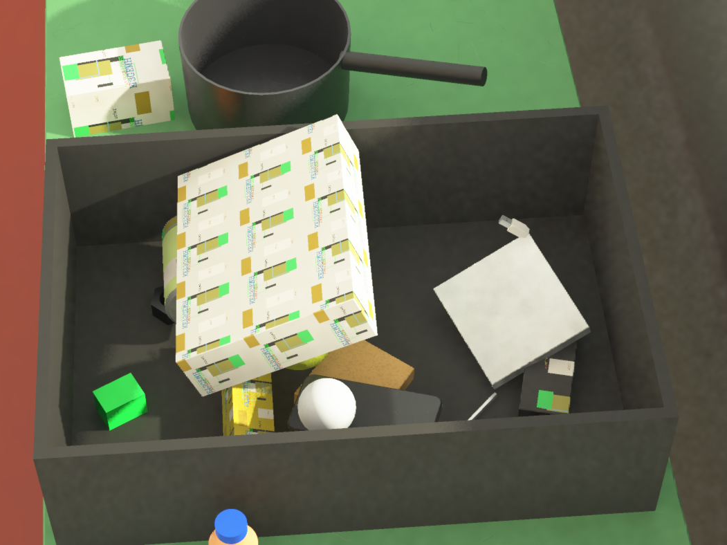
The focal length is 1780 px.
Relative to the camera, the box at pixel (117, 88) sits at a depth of 6.8 ft.
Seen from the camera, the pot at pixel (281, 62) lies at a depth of 7.2 ft.
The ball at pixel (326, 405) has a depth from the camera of 5.6 ft.
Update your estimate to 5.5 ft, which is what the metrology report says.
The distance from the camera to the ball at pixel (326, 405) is 5.5 ft.
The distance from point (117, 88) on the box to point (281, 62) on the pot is 0.7 ft.
